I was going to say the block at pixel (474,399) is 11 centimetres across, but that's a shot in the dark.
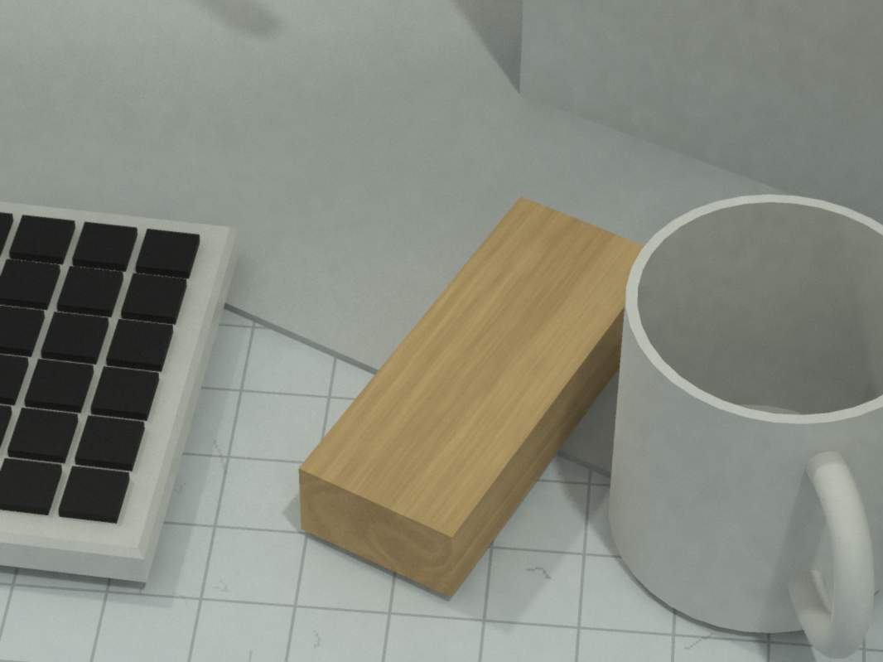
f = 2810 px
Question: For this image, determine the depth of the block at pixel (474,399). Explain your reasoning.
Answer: Actual size ~ 5.4 cm
Edge pixels: (405, 337), (558, 450)
Size in the image = sqrt((558 - 405)**2 + (450 - 337)**2) = 190 px
Depth = focal length * actual size / size in the image = 2810 * 5.4 / 190 = 79.9 cm
